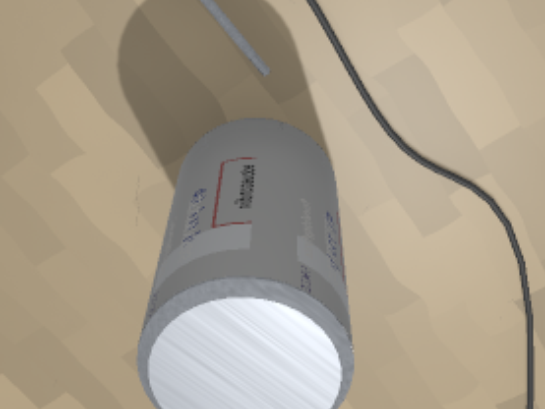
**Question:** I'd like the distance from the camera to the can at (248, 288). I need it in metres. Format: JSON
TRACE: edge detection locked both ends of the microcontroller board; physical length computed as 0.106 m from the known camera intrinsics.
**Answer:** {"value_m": 0.244}

